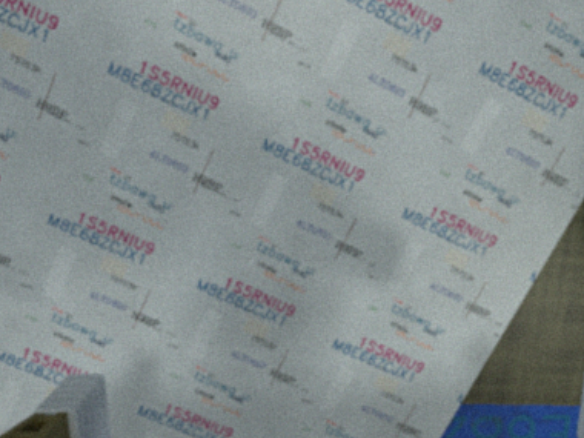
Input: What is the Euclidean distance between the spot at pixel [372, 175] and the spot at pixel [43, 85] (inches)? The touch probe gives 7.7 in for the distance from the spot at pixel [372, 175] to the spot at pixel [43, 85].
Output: 7.7
